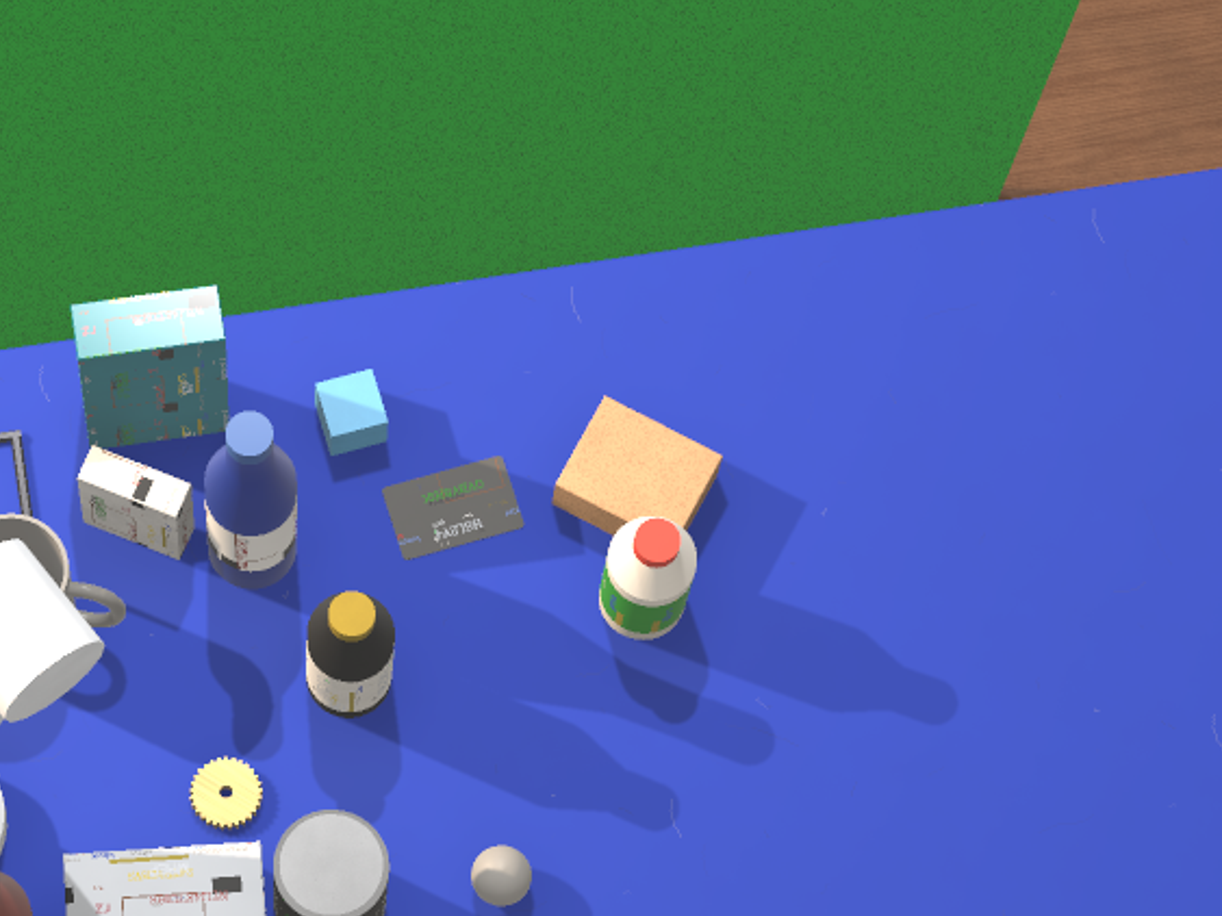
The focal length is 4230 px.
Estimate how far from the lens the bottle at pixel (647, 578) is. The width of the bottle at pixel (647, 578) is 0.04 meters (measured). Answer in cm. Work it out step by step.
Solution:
True size ≈ 4.0 cm (as stated)
Edge pixels: (606, 567), (688, 588)
Apparent size = sqrt((688 - 606)^2 + (588 - 567)^2) = 85 px
Distance = focal length * true size / apparent size = 4230 * 4.0 / 85 = 199.1 cm
